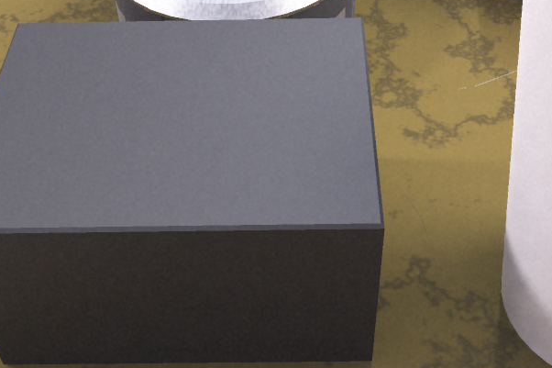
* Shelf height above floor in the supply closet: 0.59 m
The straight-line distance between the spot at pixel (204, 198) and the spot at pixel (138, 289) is 0.03 m.
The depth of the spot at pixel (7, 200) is 0.18 m.
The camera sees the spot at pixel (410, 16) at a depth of 0.32 m.
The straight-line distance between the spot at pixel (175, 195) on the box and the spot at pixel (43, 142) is 0.04 m.
